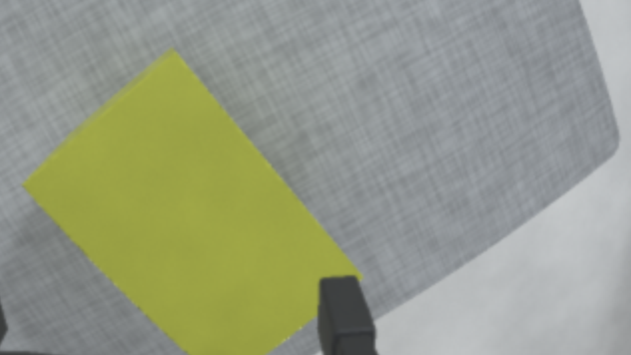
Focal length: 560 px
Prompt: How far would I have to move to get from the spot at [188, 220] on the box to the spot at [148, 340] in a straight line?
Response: 12.7 centimeters

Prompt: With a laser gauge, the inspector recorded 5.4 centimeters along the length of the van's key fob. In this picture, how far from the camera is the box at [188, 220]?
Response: 15.1 centimeters

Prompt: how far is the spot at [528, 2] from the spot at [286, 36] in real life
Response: 12.8 centimeters

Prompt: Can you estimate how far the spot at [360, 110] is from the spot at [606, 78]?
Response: 15.2 centimeters

